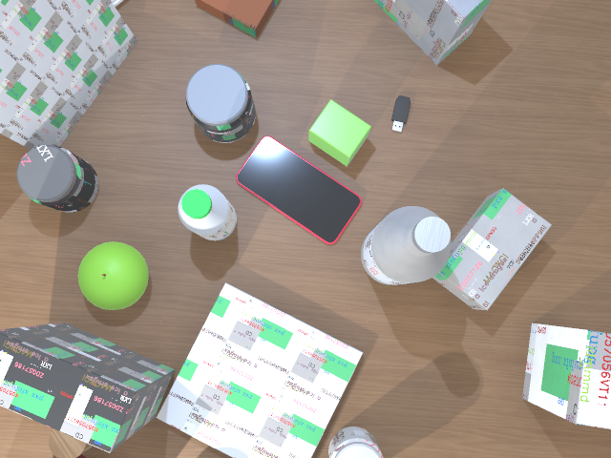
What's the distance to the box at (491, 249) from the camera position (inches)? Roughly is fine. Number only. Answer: 33
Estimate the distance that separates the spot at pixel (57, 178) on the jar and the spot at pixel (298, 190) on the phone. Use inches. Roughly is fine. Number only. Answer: 11
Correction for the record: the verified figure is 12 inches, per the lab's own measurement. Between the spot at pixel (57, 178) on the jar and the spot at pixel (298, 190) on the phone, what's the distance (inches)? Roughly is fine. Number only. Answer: 12
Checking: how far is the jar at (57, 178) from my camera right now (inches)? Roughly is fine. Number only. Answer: 35
